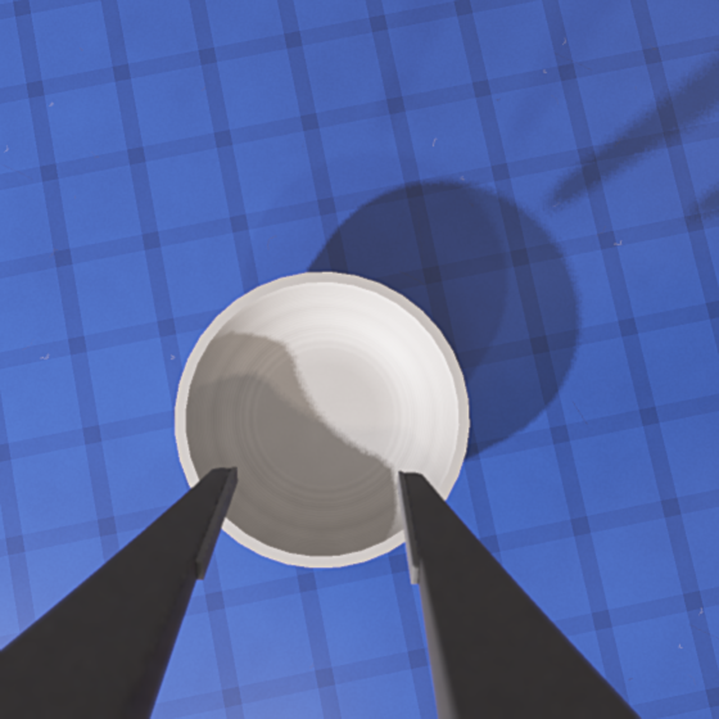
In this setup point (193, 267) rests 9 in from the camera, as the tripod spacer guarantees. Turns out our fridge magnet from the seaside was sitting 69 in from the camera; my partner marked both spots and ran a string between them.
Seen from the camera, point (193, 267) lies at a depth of 9 in.
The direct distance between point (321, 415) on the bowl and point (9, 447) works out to 5 in.
